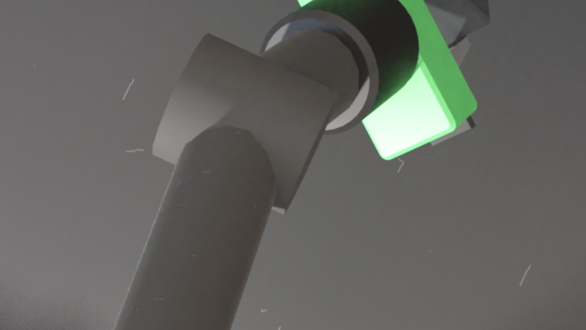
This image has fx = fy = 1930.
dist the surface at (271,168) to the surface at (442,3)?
Somewhere around 22.7 centimetres.
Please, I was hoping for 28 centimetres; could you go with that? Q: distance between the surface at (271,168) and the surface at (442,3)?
They're about 22.7 centimetres apart.
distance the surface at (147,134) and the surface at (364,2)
I'd say 39 centimetres.
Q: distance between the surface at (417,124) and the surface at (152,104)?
My estimate is 36.1 centimetres.
